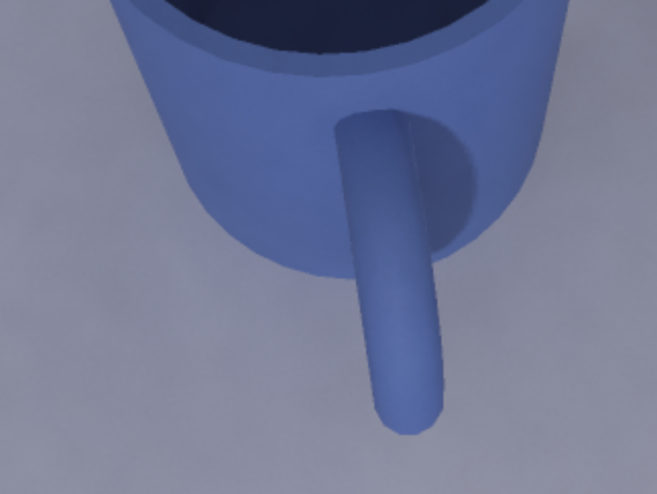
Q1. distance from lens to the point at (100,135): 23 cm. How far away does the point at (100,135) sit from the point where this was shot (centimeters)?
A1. 23 cm

